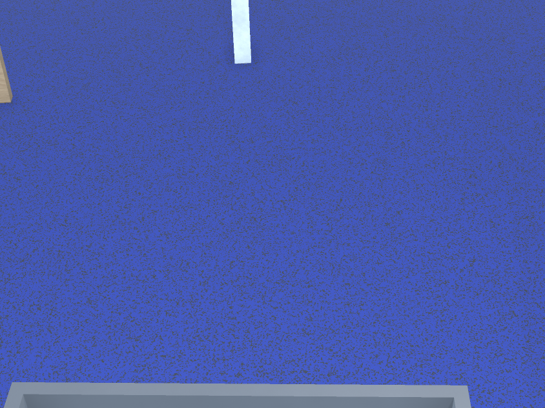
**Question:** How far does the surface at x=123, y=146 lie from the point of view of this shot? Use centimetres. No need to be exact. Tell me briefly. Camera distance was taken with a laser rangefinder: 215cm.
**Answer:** That's given as 215cm.

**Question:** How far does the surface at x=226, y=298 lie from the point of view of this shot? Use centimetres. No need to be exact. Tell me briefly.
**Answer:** The depth is 174cm.

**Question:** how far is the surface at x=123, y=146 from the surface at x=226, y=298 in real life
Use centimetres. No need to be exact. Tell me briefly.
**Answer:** It comes to 59cm.

